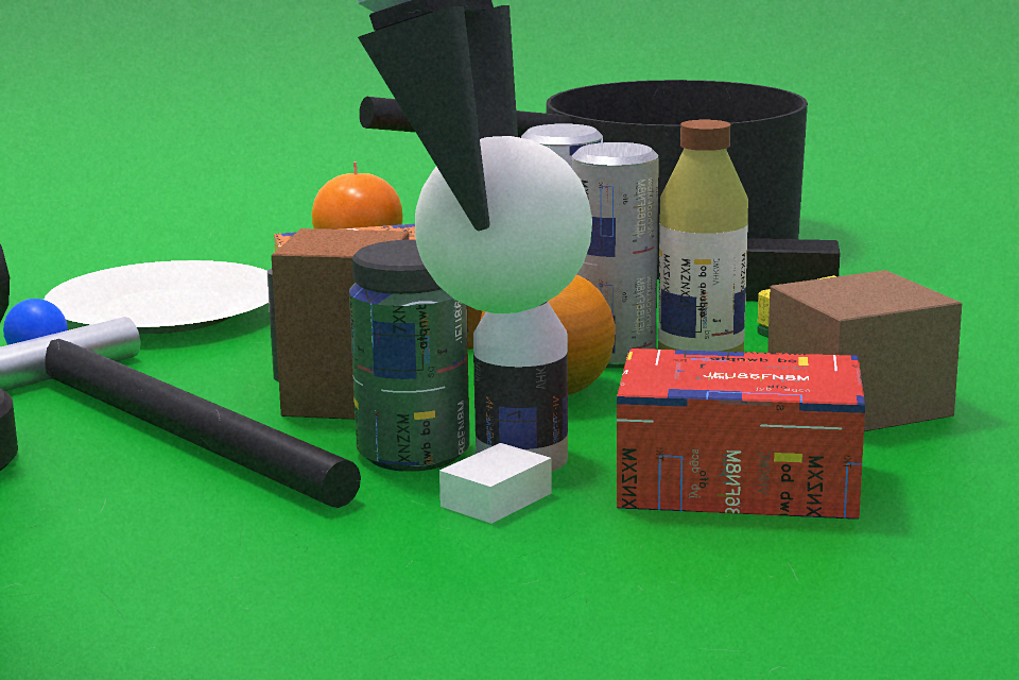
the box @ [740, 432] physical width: 12 cm
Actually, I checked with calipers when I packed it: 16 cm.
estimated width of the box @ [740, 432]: 16 cm
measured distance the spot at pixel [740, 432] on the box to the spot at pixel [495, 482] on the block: 16 cm
